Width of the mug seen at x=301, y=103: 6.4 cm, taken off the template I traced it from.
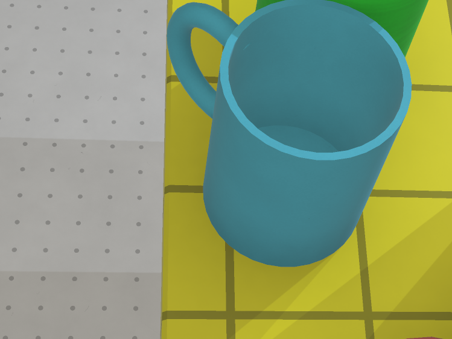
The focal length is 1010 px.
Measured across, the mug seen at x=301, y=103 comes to 6.4 cm.
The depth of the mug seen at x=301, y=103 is 34.6 cm.
